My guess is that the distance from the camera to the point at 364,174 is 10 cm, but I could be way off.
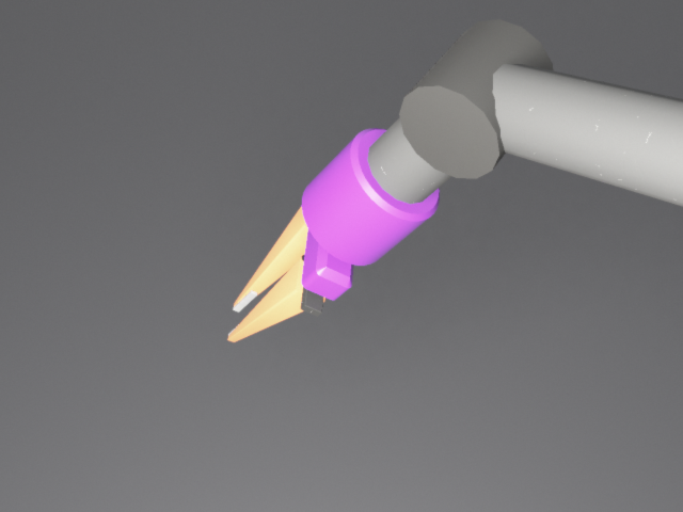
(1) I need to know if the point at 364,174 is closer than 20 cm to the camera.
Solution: no
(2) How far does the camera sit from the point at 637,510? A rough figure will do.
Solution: about 84 cm
